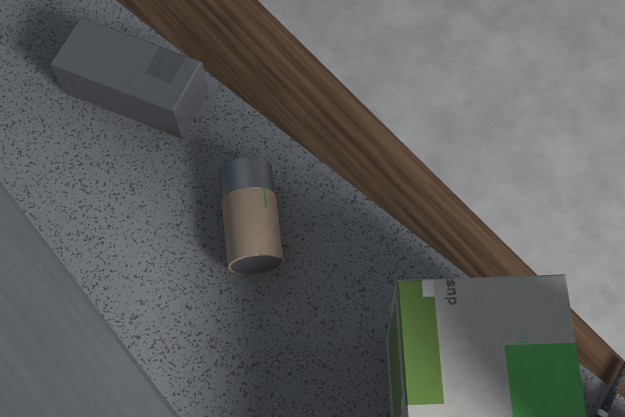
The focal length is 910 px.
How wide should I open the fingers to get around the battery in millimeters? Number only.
25
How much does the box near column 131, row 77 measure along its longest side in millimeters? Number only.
74
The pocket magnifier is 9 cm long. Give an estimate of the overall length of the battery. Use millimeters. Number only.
55
